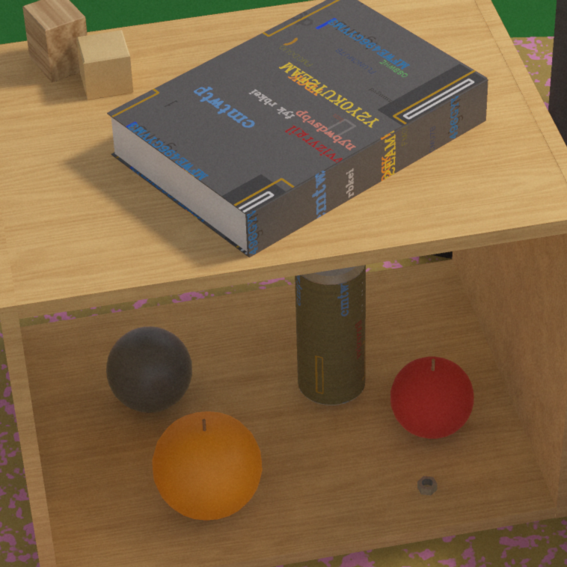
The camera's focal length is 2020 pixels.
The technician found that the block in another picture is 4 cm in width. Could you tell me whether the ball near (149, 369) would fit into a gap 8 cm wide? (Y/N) Y
